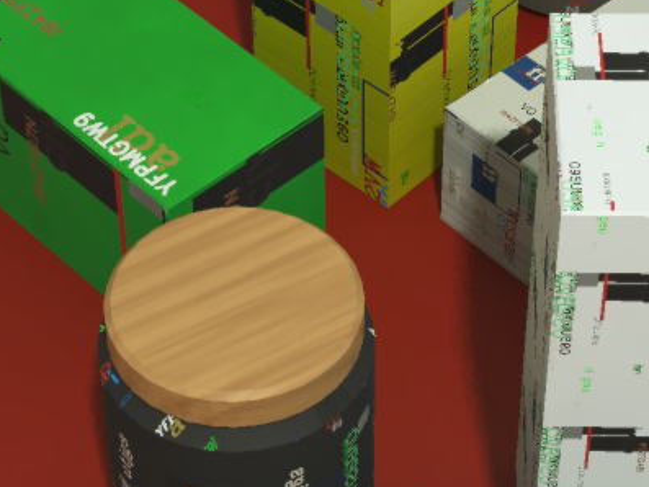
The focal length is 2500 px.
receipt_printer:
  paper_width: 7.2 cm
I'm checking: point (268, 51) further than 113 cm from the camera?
No.
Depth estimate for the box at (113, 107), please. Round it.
82 cm.
